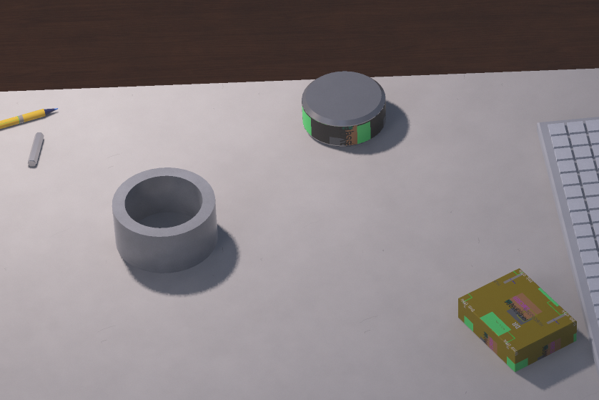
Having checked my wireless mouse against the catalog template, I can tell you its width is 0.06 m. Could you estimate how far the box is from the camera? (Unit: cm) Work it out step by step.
Real size ≈ 9.4 cm
Endpoints: (483, 286), (552, 353)
Size in the image = √((552 - 483)² + (353 - 286)²) = 96 px
Focal length ≈ 3180 px
Distance = focal length · real size / size in the image = 3180 · 9.4 / 96 = 311.4 cm
